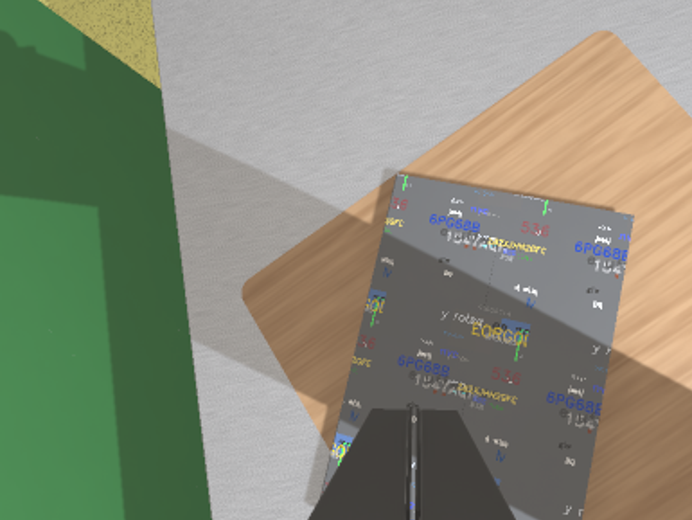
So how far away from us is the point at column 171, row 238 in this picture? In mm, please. 954 millimetres
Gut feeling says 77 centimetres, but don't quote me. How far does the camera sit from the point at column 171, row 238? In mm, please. 954 millimetres
